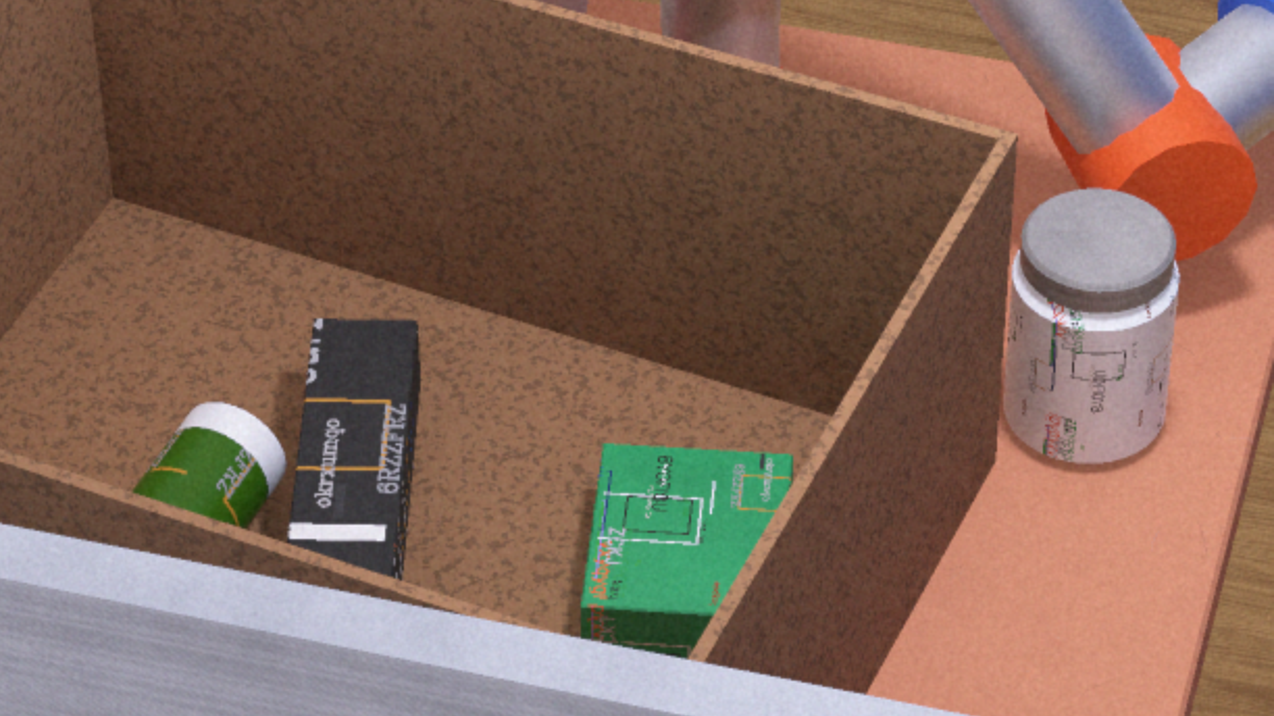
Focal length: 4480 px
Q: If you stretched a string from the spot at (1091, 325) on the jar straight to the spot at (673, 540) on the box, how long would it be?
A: 0.18 meters
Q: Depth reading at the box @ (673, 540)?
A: 1.7 meters
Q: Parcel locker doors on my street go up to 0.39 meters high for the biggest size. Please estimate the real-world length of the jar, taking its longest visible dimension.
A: 0.11 meters
